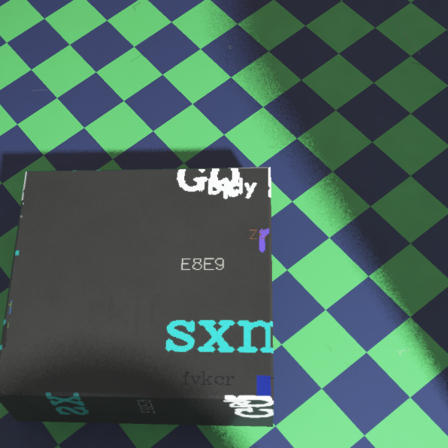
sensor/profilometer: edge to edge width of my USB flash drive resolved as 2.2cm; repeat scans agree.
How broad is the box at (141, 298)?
Just about 8.1cm.

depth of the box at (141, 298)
It's 26.3cm away.

